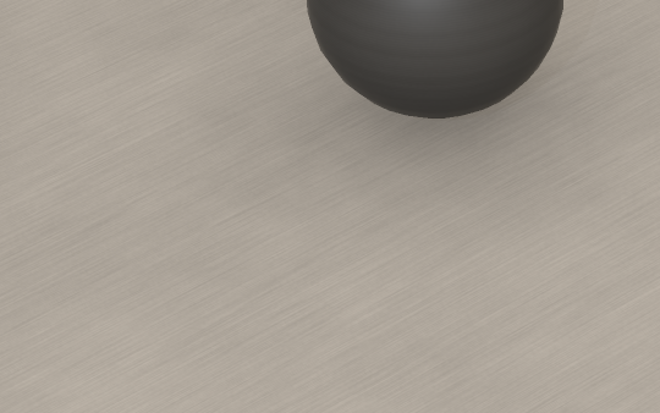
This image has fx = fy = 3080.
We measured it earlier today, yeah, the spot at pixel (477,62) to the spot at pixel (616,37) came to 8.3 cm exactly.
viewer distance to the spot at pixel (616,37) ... 92.2 cm
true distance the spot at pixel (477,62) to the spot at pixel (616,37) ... 8.3 cm
